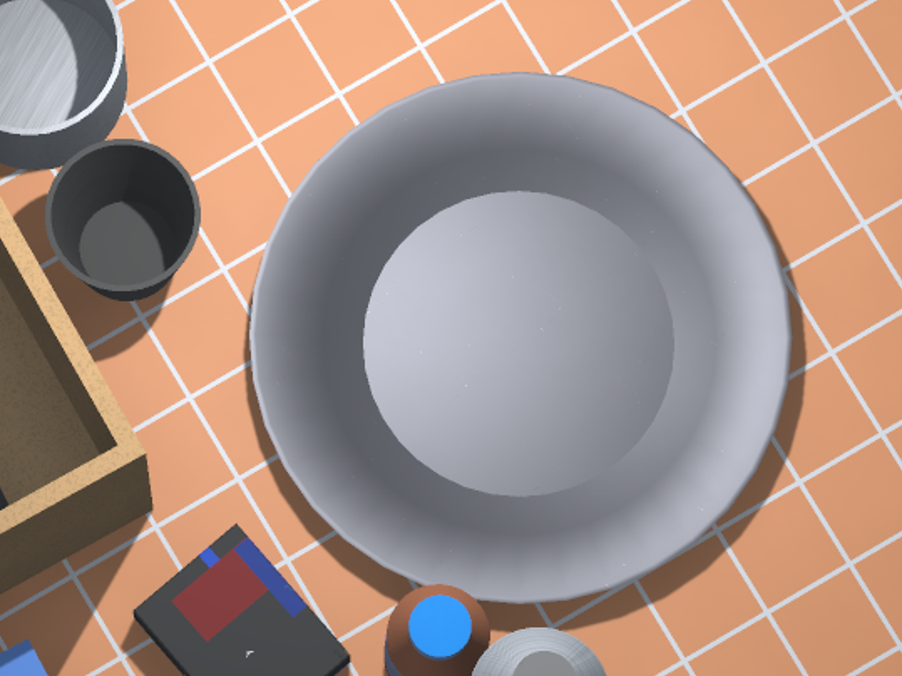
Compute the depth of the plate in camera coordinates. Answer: Approximately 2.95 metres.
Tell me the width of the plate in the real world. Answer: Approximately 0.27 metres.
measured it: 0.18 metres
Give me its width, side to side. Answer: 0.18 metres.
